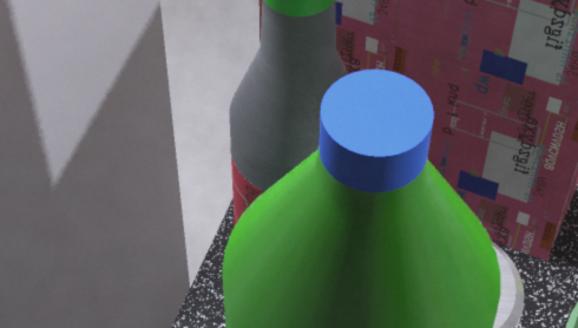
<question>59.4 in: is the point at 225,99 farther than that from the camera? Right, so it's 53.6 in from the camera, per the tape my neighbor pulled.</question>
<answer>No</answer>
